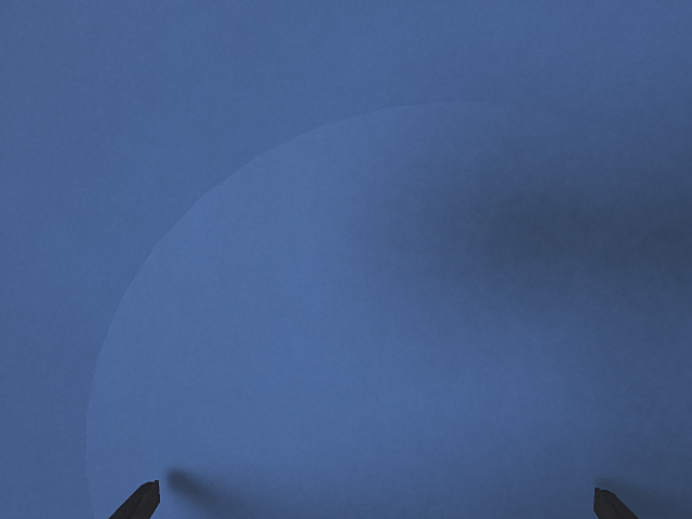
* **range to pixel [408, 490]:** 118 millimetres
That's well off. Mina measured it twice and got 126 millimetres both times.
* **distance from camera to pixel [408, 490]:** 126 millimetres
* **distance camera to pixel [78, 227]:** 115 millimetres
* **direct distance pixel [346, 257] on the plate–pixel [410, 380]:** 29 millimetres
